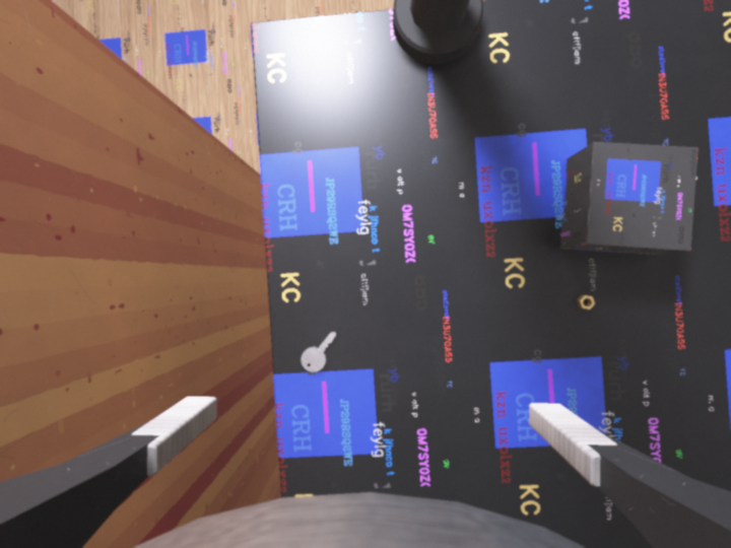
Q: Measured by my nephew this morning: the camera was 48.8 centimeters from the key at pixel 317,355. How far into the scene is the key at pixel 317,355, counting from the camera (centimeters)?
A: 48.8
